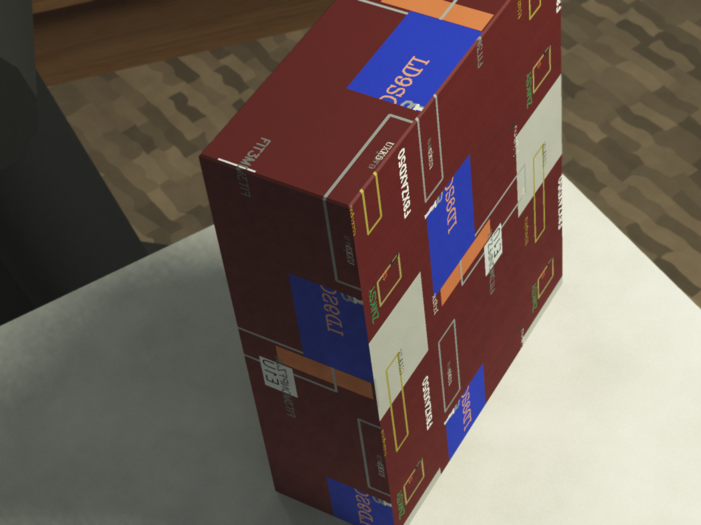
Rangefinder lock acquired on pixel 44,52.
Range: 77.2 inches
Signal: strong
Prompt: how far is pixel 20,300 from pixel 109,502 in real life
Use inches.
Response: Around 13.9 inches

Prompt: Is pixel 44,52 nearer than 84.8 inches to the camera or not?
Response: Yep

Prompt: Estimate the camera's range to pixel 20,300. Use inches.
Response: Around 35.3 inches

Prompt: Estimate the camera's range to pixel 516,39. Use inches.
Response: Around 19.3 inches

